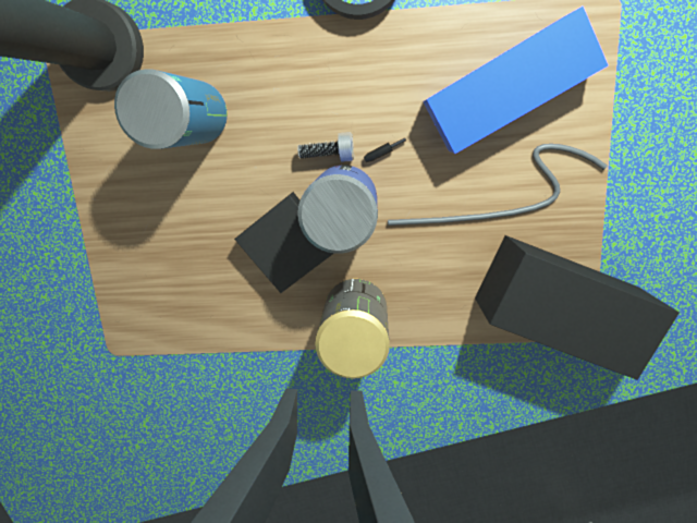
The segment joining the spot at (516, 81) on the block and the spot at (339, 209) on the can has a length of 21.3 cm.
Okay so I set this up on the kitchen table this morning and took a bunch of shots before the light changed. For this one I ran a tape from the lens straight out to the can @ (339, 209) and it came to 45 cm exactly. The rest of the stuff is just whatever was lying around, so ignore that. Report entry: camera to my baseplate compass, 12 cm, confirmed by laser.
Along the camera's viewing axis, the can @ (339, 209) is 45 cm out.
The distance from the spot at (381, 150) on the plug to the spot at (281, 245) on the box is 15.2 cm.
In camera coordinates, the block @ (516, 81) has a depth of 47.4 cm.
